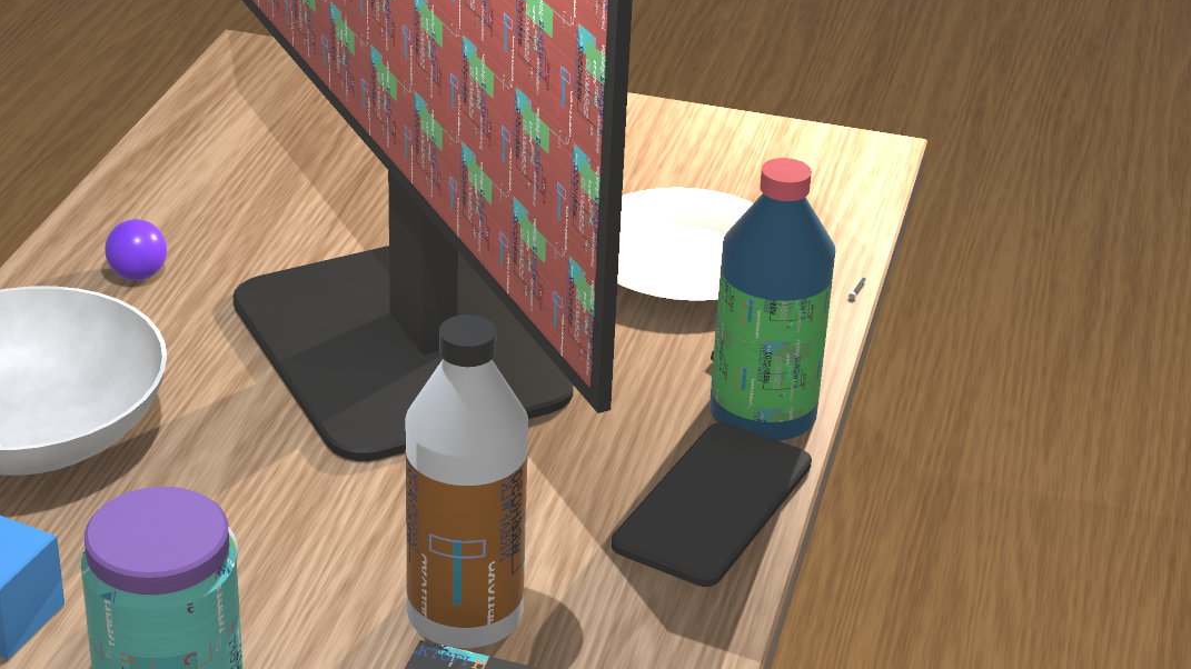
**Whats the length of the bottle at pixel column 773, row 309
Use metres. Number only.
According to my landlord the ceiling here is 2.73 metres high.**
0.18

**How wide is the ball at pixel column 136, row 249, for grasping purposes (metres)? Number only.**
0.04

